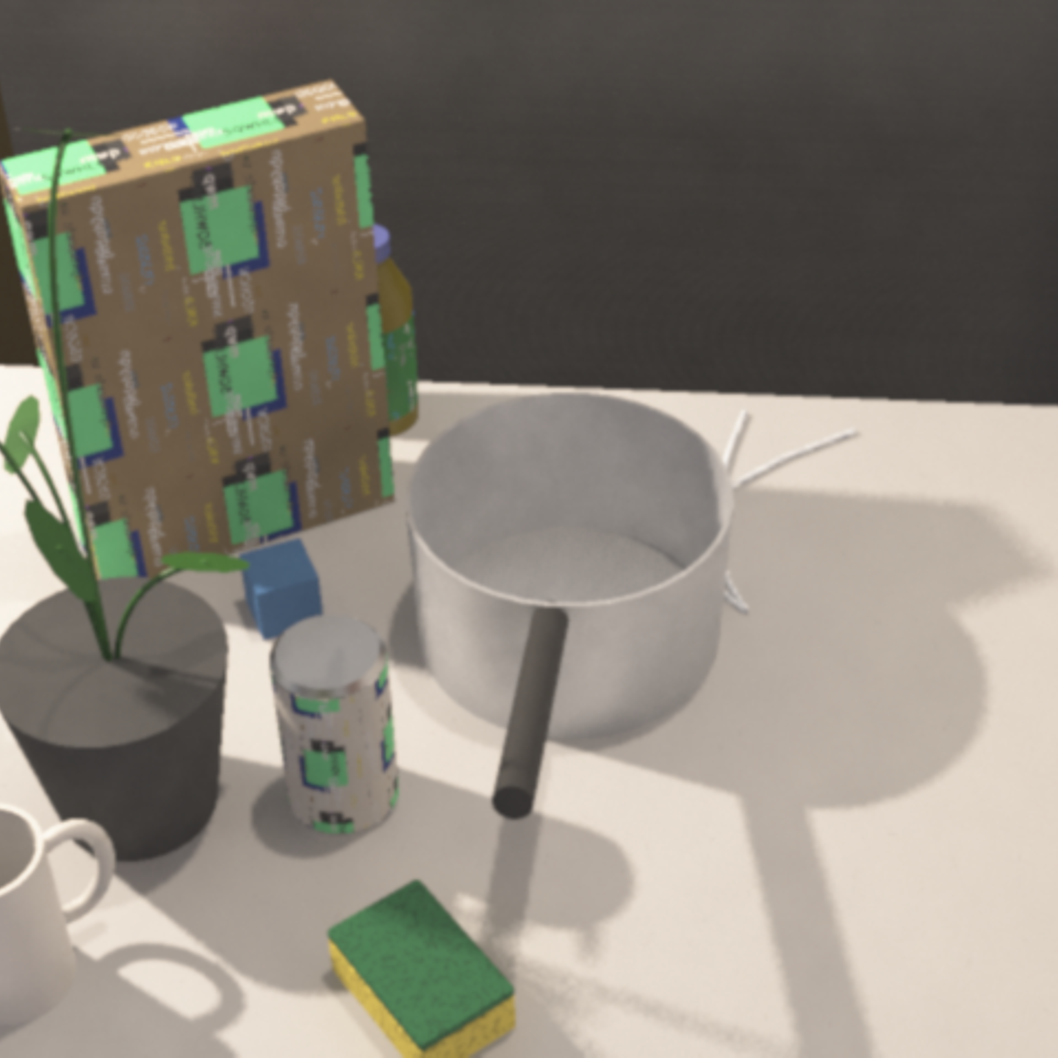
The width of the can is 0.064 m.
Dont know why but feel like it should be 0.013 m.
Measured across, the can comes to 0.064 m.
